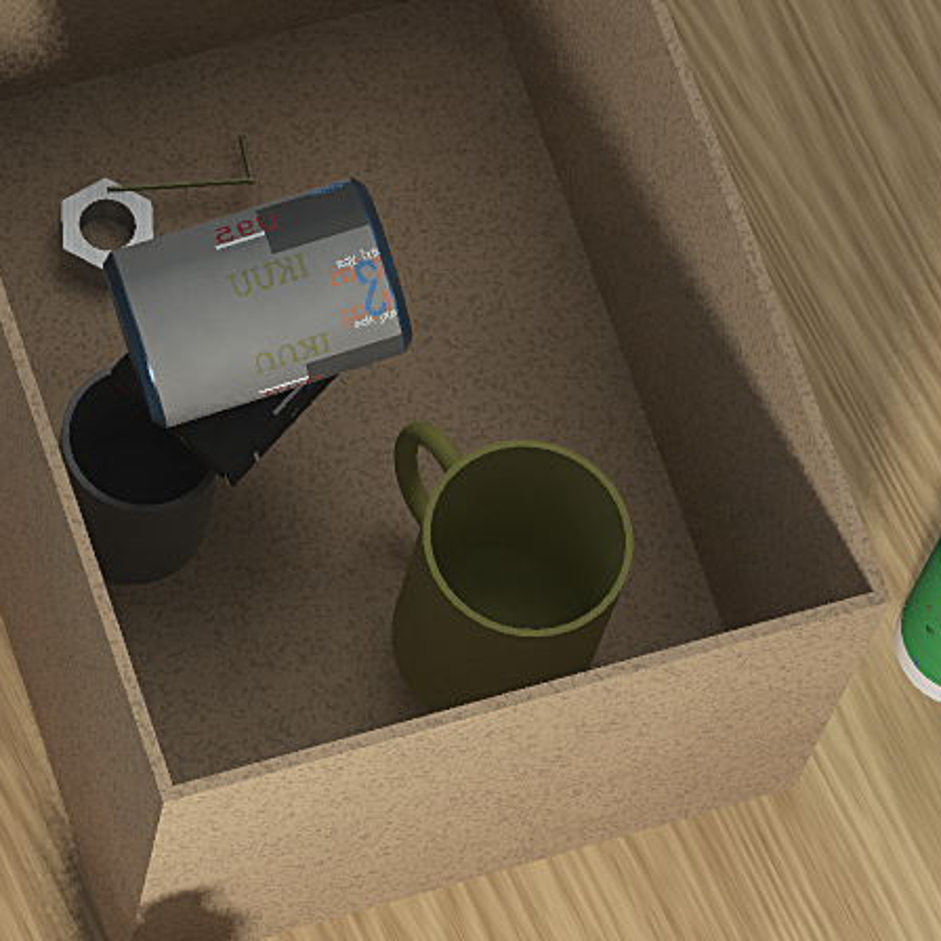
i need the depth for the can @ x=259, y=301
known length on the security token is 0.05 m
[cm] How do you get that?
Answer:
True size ≈ 11.0 cm
Edge pixels: (127, 343), (392, 260)
Size in the image = √((392 - 127)² + (343 - 260)²) = 278 px
Focal length ≈ 6110 px
Depth = focal length × true size / size in the image = 6110 × 11.0 / 278 = 241.8 cm
